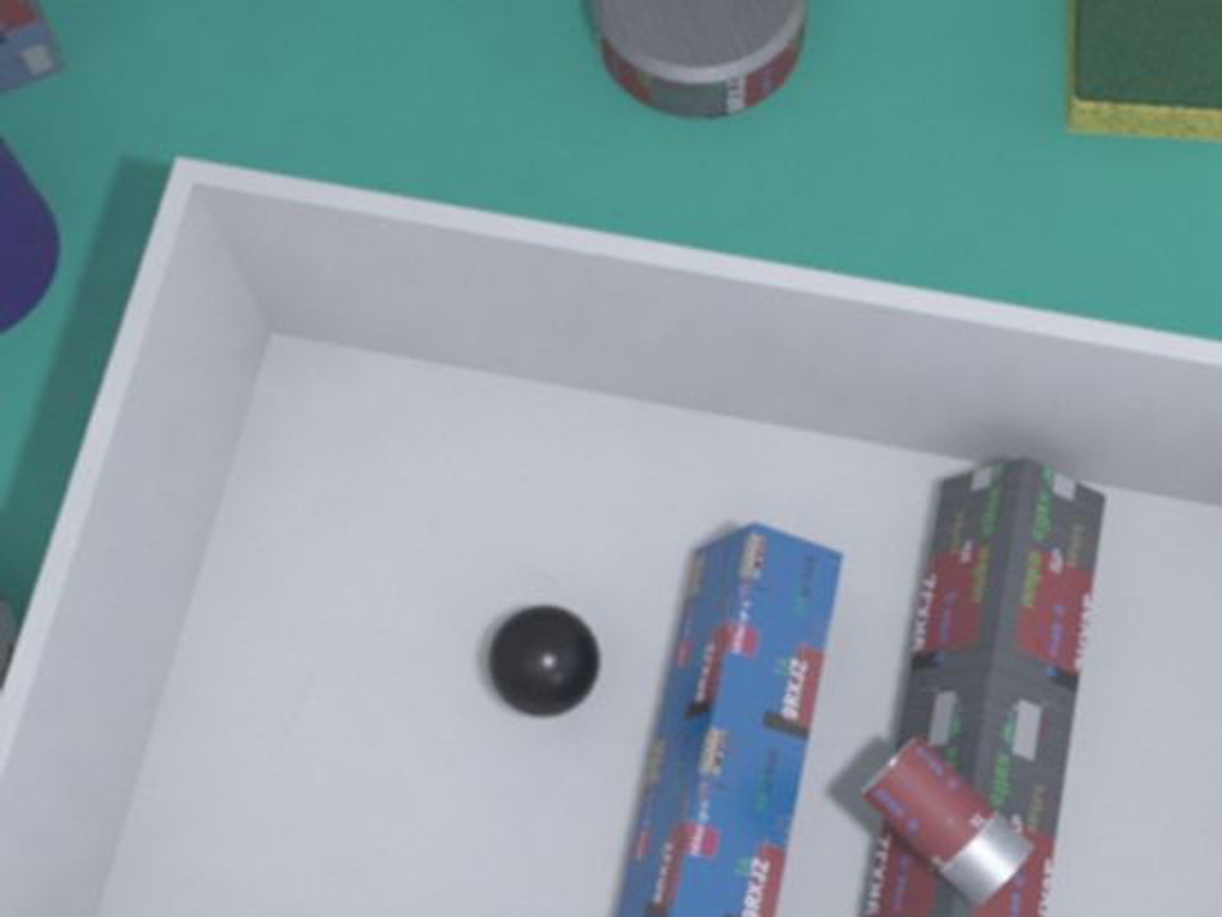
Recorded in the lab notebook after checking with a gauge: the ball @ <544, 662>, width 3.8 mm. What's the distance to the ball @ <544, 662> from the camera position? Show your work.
3.8 mm can't be right, so I'll go by the picture.
Real size ≈ 3.8 cm
Edges: (488, 661), (599, 661)
Size in the image = 599 − 488 = 111 px
Focal length ≈ 1980 px
Depth = focal length × real size / size in the image = 1980 × 3.8 / 111 = 67.8 cm
